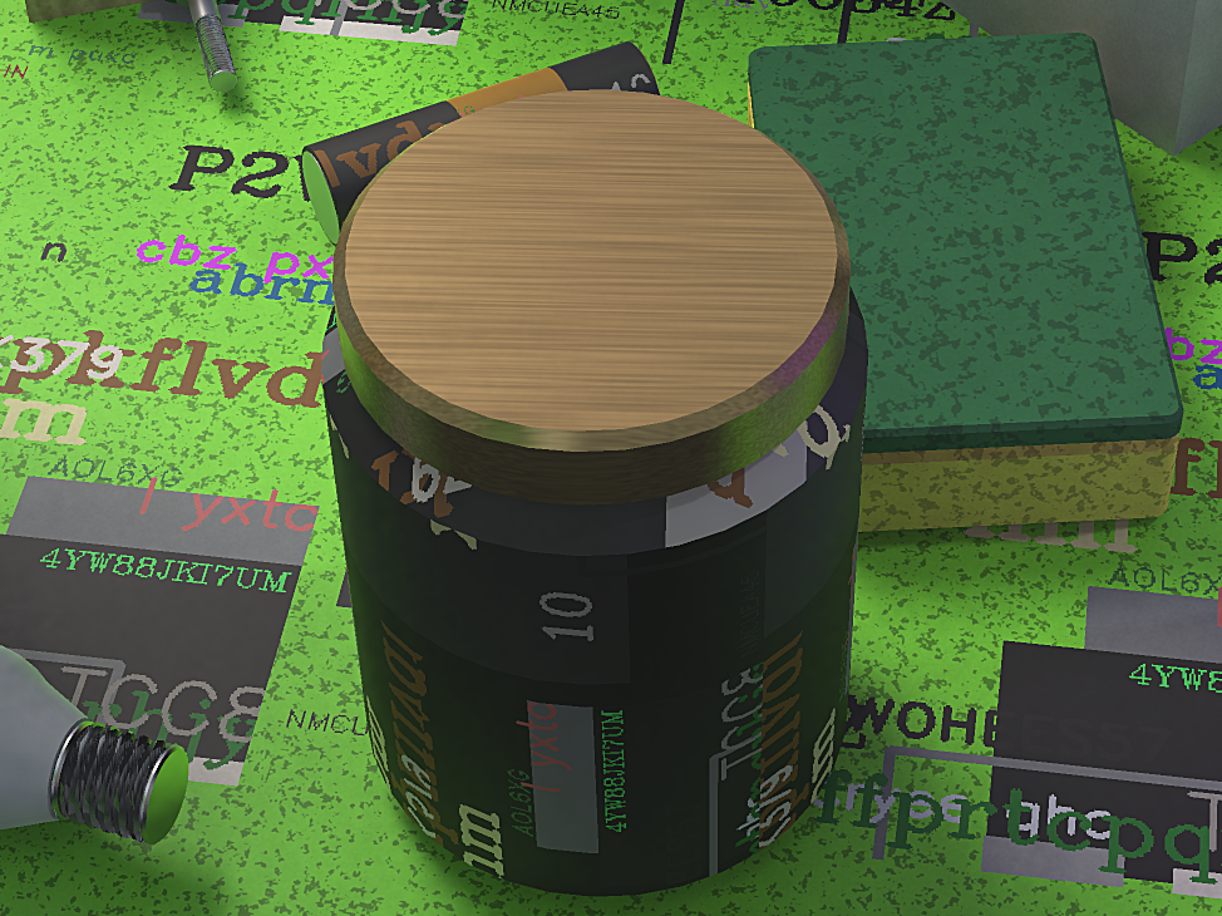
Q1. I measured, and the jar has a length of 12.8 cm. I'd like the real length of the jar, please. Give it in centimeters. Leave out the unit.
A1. 12.8

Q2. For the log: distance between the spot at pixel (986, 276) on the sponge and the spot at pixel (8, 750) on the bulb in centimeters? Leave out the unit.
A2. 19.4

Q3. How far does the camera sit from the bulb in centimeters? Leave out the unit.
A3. 48.2

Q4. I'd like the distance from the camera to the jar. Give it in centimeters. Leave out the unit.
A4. 41.9

